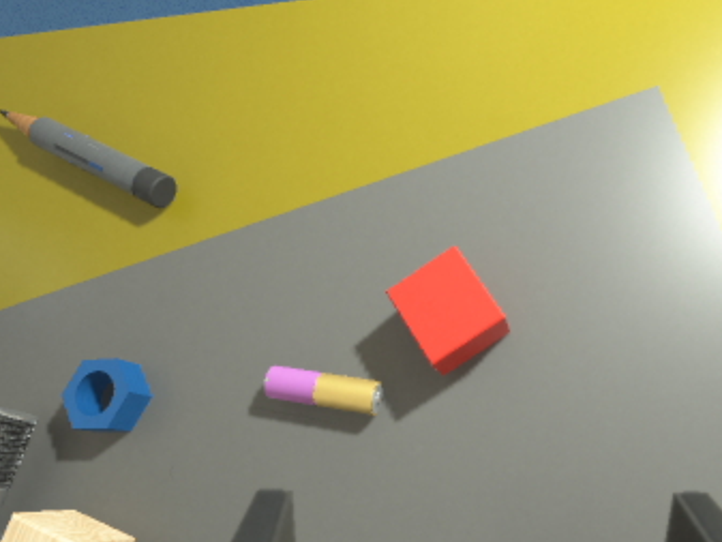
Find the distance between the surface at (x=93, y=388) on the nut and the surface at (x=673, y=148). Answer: Around 0.289 metres
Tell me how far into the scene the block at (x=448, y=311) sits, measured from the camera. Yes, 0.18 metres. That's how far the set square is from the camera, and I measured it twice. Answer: Around 0.24 metres
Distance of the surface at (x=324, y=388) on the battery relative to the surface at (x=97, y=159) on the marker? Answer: Around 0.18 metres
